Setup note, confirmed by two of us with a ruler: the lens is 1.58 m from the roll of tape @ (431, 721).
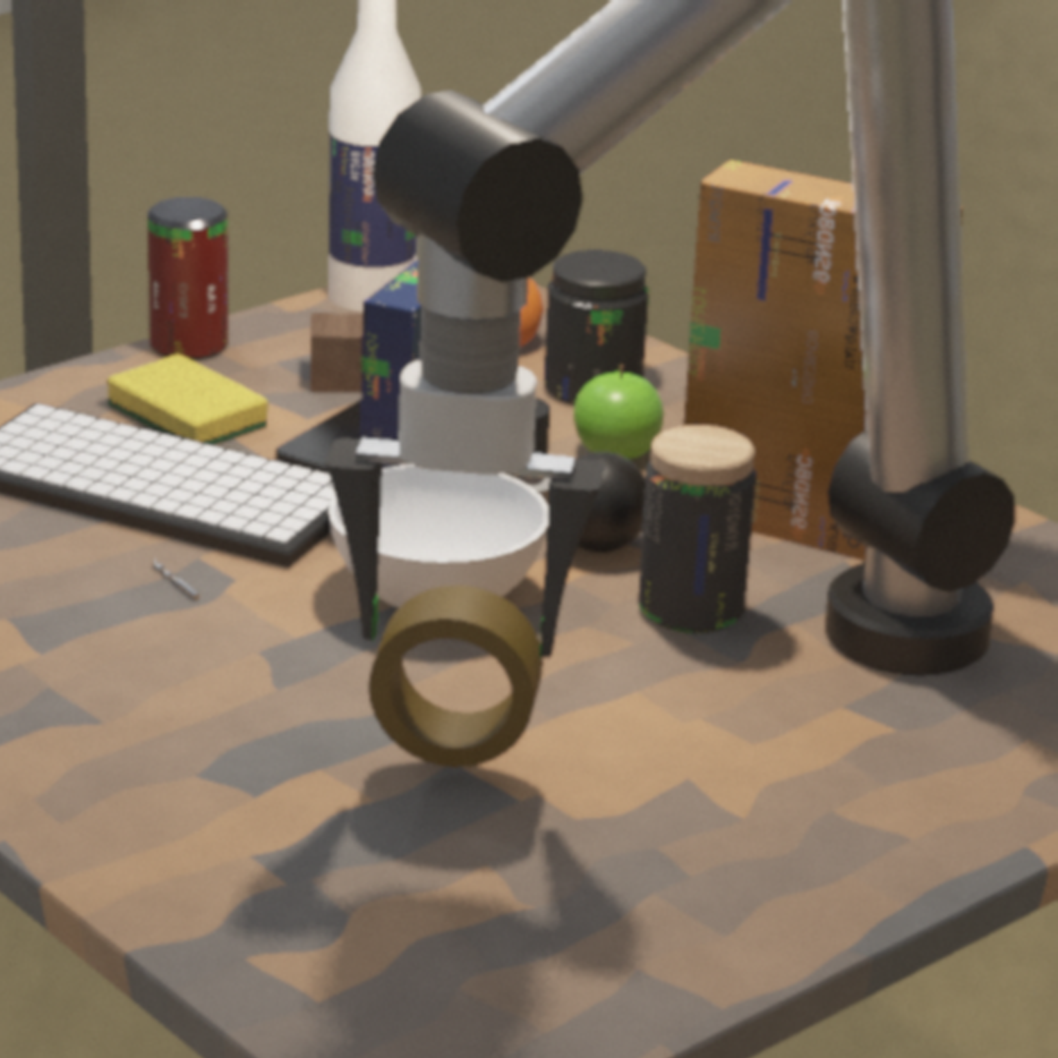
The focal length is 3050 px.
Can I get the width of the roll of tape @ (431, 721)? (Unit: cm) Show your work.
Distance ≈ 158.0 cm (as stated)
Edges: (376, 656), (534, 695)
Span in the image = sqrt((534 - 376)^2 + (695 - 656)^2) = 163 px
Physical span = distance * span in the image / focal length = 158.0 * 163 / 3050 = 8.4 cm
